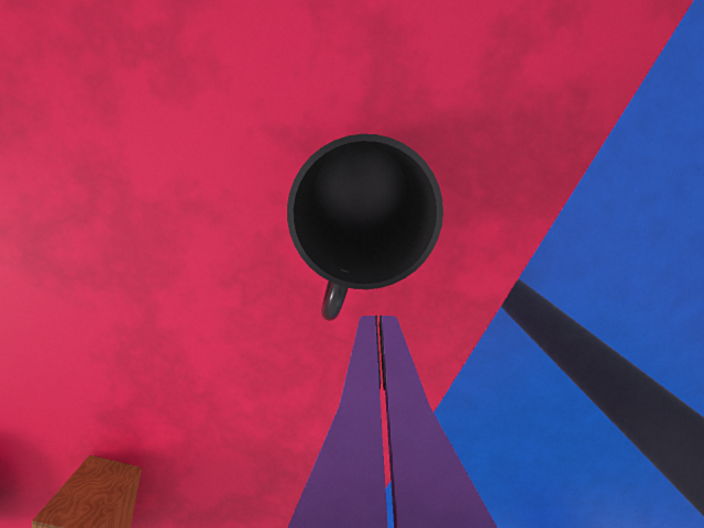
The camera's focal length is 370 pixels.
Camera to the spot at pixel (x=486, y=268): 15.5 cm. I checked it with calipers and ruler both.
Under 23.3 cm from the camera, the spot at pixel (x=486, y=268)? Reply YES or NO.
YES
